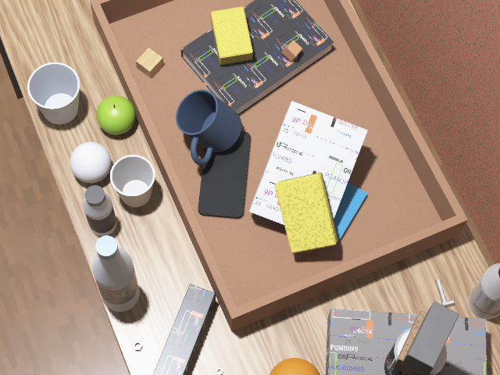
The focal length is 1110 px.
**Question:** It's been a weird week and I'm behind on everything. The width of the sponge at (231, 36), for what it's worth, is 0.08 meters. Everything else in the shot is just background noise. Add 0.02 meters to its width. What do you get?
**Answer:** 0.1 meters

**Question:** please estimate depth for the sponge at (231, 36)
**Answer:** approx. 2.52 meters

